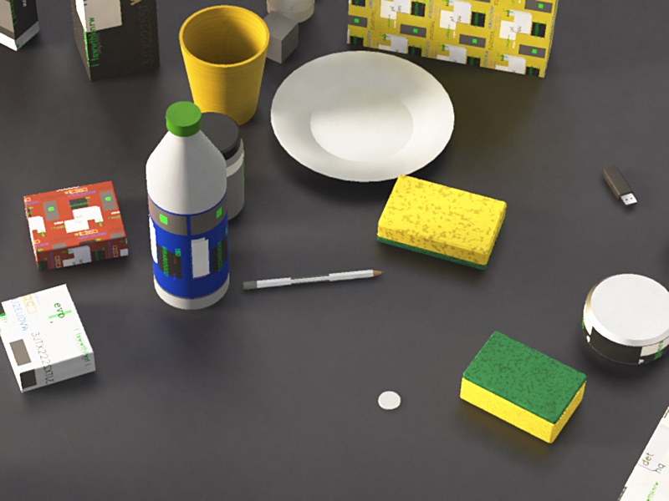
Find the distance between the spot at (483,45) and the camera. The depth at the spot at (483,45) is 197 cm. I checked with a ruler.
197 cm
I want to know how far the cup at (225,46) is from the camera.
~193 cm
